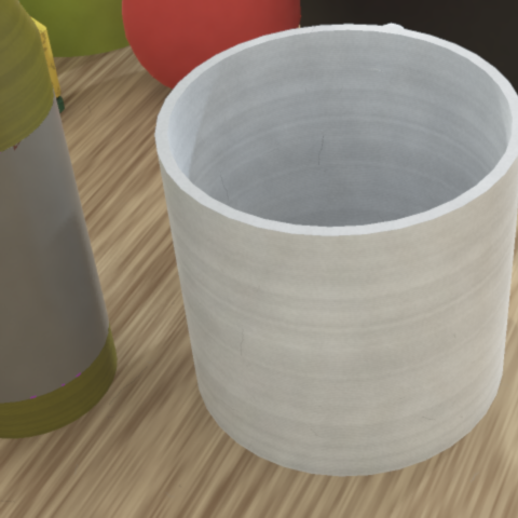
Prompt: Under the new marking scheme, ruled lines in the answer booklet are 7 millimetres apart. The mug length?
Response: ~121 millimetres

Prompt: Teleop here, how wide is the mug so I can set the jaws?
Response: ~84 millimetres

